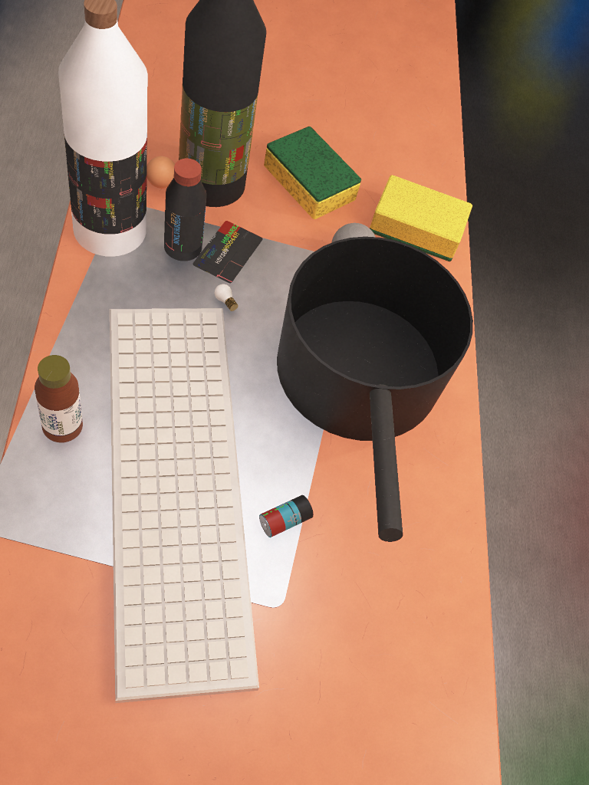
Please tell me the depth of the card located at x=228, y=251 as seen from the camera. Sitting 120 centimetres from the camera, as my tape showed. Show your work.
Depth = 120.0 cm, as given
So the depth is 120.0 cm.
